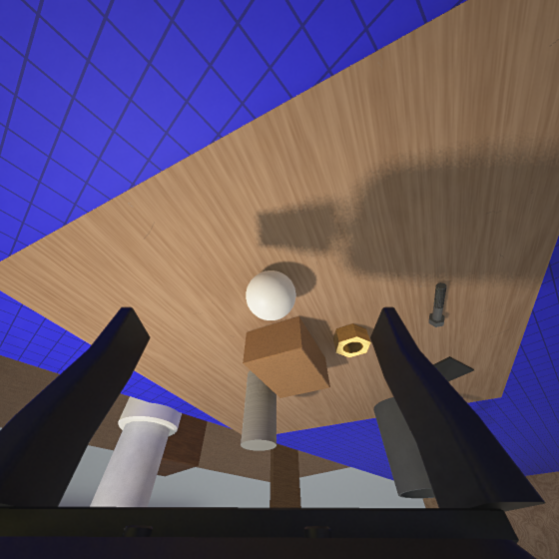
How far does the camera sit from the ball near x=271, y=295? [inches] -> 6.8 inches
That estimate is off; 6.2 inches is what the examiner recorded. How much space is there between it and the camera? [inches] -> 6.2 inches
